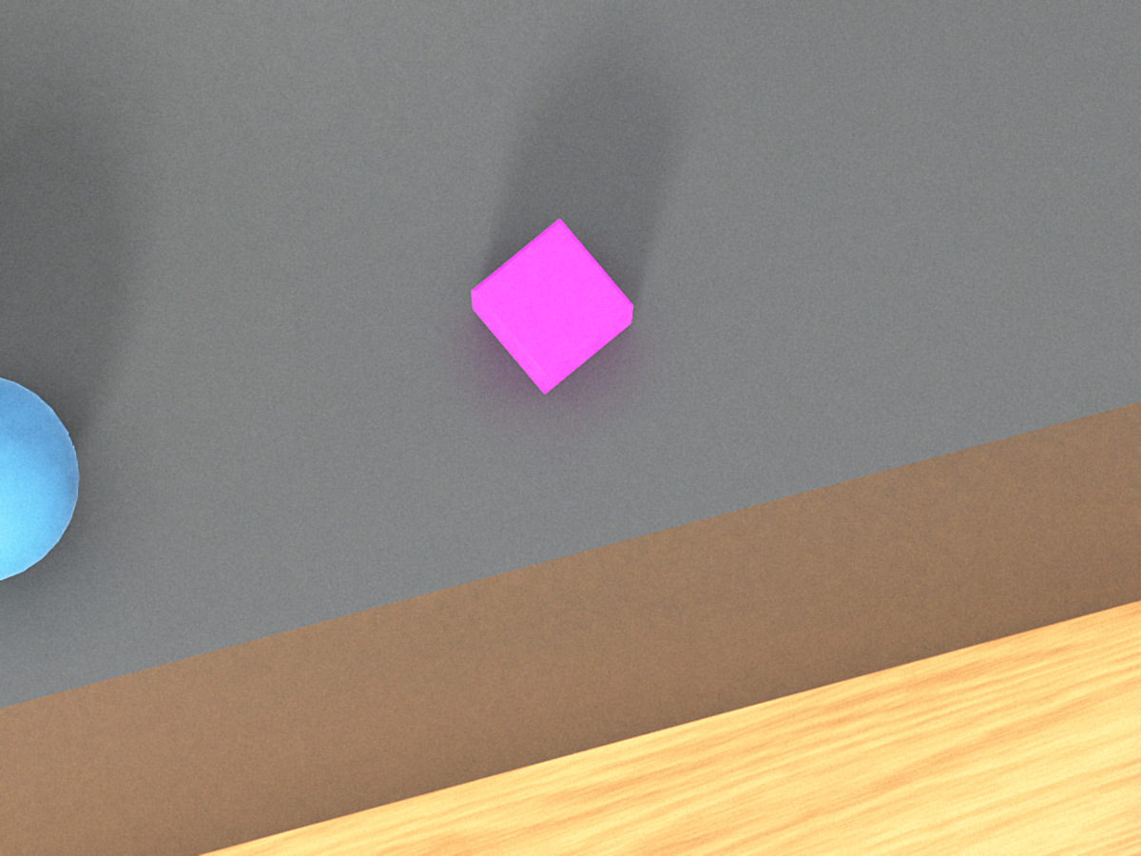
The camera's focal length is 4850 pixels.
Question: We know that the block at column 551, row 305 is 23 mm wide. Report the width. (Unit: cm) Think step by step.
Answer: Physical size = 2.3 cm (given)
There's nothing to calculate: the width is 2.3 cm.
